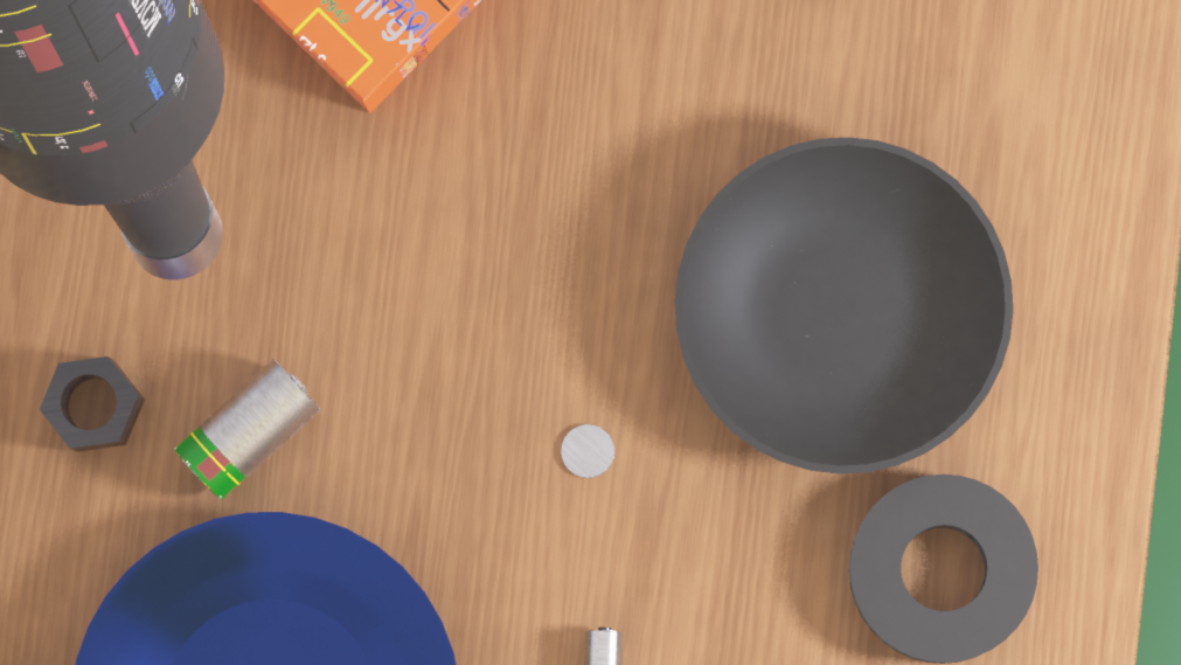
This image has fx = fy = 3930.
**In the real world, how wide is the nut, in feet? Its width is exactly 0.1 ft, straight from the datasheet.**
0.1 ft

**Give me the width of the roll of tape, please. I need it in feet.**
roughly 0.2 ft

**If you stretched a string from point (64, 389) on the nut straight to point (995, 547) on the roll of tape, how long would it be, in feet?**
roughly 1 ft

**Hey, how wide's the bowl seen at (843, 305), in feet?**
roughly 0.4 ft

